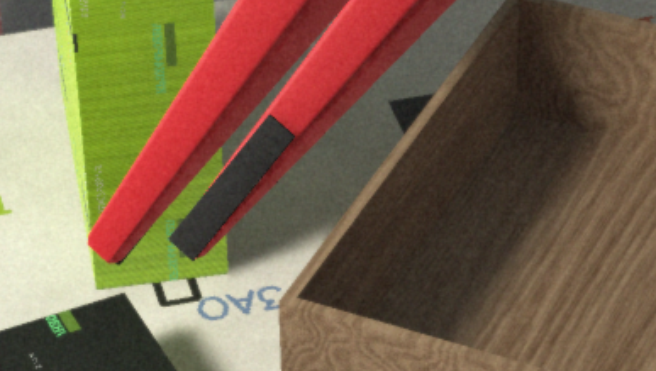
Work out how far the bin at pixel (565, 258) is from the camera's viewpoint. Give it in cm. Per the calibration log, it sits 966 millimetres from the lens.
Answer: It's 96.6 centimeters, as stated.
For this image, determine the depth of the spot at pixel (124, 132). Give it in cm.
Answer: That's 92.1 centimeters.
